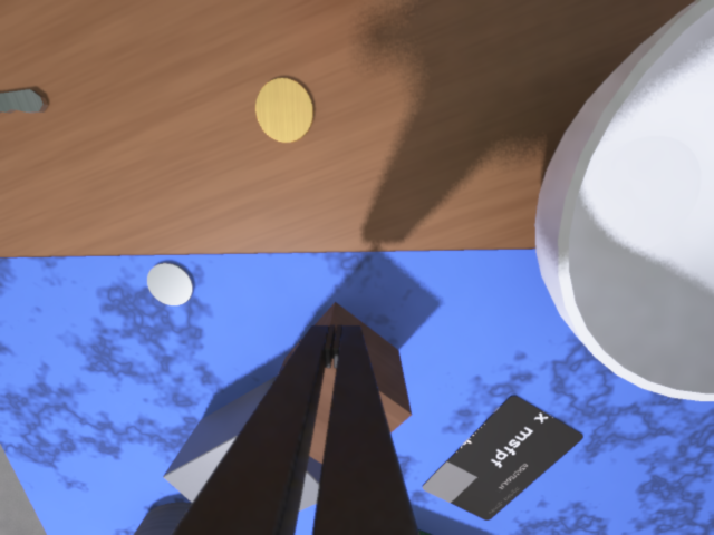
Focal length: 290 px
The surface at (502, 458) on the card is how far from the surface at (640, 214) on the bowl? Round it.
0.15 m
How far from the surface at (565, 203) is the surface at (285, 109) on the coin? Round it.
0.1 m
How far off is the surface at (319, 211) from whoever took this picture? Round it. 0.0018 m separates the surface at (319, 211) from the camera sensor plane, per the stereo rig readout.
I think there's been a mix-up: it looks like 0.13 m, not 0.0018 m.
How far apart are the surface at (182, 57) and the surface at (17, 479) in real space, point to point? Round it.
2.07 m
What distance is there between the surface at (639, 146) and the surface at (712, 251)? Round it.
0.06 m
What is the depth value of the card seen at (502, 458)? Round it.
0.17 m
